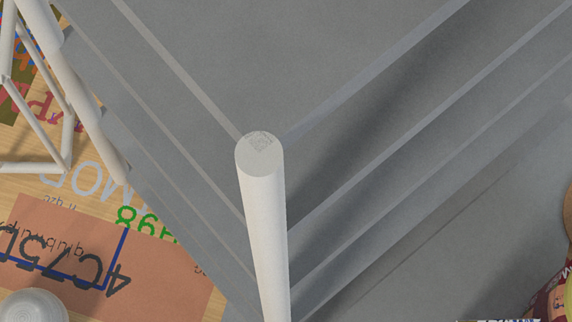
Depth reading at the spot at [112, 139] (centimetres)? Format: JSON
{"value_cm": 78}
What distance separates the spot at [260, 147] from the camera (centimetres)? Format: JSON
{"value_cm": 36}
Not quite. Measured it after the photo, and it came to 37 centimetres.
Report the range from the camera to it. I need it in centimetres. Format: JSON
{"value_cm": 37}
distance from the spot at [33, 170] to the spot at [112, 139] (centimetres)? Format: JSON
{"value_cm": 17}
